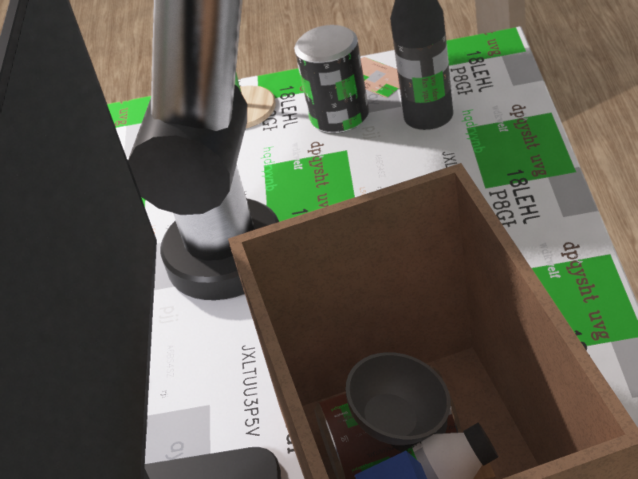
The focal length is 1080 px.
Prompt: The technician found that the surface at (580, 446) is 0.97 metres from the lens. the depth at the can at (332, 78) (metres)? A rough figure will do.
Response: 1.56 metres

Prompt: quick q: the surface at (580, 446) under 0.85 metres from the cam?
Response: nope

